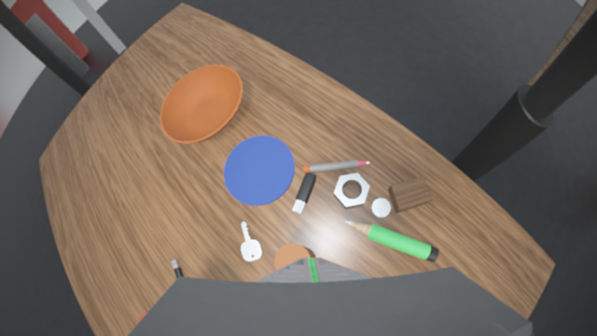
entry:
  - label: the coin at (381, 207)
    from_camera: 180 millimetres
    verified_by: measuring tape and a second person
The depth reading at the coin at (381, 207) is 180 millimetres.
